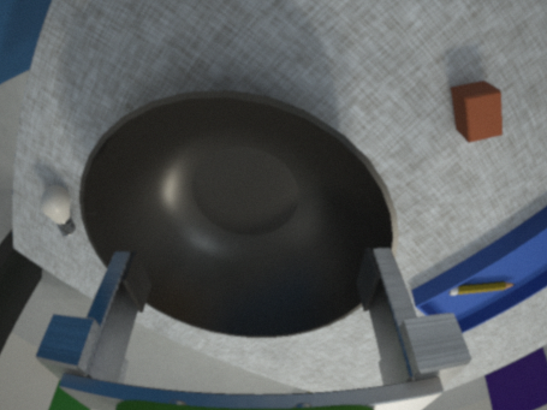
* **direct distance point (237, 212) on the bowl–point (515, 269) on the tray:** 29 cm
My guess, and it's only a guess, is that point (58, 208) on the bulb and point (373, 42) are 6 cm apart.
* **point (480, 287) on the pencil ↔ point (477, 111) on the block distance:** 20 cm
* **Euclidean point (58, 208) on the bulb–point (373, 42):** 27 cm
